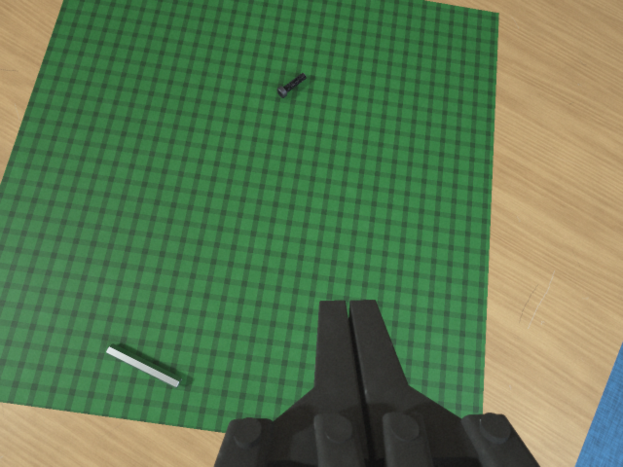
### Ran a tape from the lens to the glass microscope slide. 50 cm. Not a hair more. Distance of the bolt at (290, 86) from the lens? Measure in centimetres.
25 cm

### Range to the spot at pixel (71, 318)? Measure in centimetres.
21.7 cm

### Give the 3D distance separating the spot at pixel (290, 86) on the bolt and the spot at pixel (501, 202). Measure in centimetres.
16.8 cm

